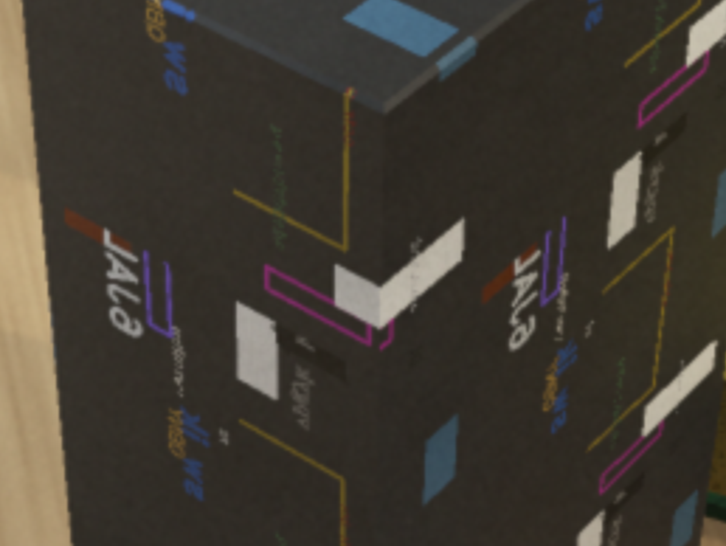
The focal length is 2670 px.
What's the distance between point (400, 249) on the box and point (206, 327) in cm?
4
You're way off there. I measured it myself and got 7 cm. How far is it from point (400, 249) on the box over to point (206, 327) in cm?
7
